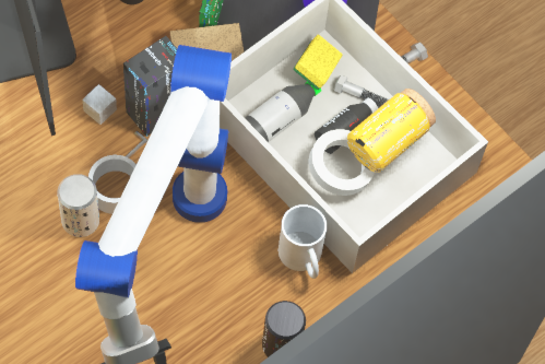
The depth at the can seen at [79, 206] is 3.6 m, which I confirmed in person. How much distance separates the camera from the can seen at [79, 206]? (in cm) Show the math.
Distance from the camera ≈ 360.0 cm (your figure)
So the depth is 360.0 cm.
